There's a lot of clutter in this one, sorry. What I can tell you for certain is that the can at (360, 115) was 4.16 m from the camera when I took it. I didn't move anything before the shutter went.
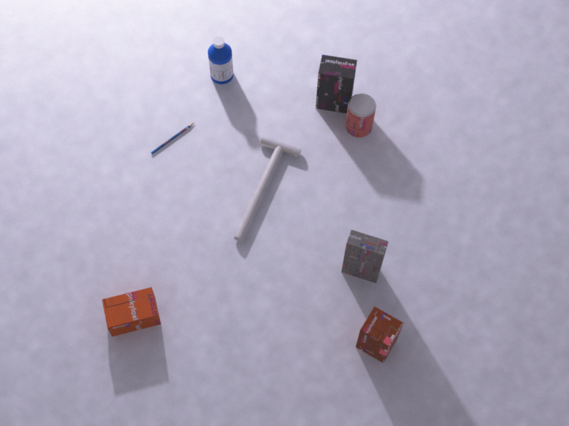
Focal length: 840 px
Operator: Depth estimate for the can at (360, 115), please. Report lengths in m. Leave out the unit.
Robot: 4.16
